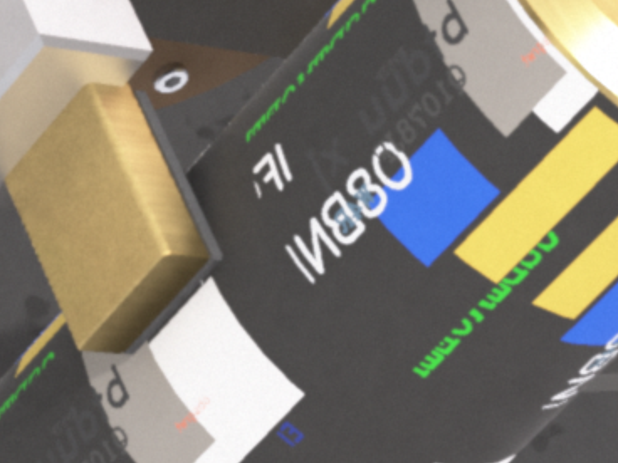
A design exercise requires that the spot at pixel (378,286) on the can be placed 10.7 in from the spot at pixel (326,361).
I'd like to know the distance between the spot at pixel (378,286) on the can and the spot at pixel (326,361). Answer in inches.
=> 0.5 in
